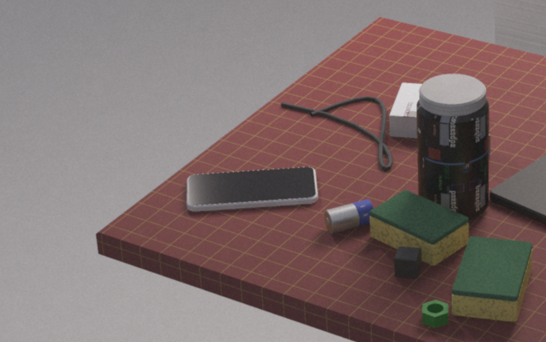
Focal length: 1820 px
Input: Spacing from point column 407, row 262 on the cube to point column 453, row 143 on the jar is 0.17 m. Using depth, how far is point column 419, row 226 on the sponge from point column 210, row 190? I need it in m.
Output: 0.32
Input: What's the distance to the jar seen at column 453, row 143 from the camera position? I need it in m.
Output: 2.34
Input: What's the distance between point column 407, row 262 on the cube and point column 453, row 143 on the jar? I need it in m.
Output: 0.17
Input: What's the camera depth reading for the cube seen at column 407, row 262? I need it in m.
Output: 2.29
